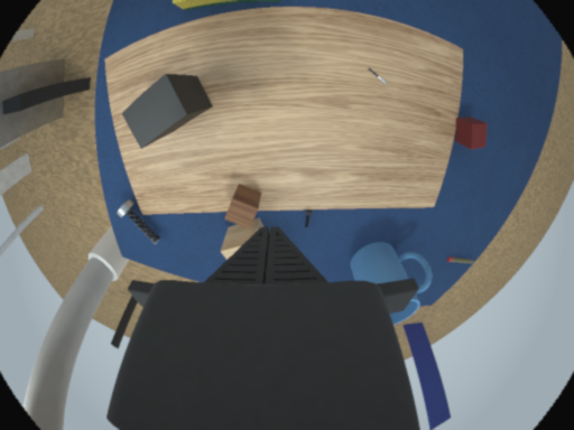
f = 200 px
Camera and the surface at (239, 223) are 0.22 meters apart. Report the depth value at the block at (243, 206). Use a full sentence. The block at (243, 206) has a depth from the camera of 0.208 meters.
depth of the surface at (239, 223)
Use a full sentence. Relative to the camera, the surface at (239, 223) sits at a depth of 0.22 meters.
